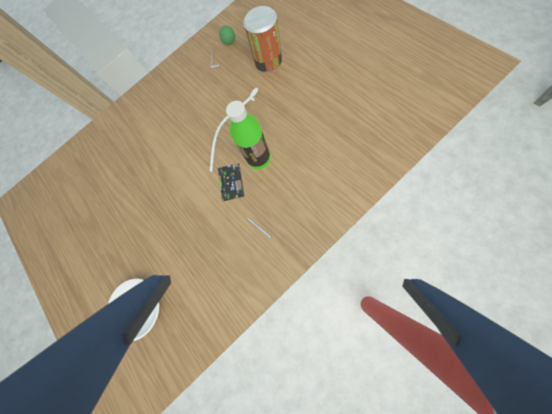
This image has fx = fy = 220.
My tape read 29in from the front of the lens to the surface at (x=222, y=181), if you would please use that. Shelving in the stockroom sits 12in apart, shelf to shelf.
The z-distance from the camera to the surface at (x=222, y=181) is 29in.
